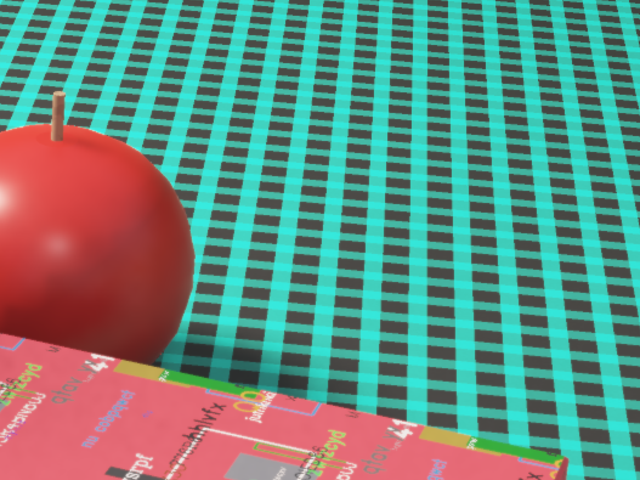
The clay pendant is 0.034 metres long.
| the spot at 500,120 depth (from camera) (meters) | 0.71 |
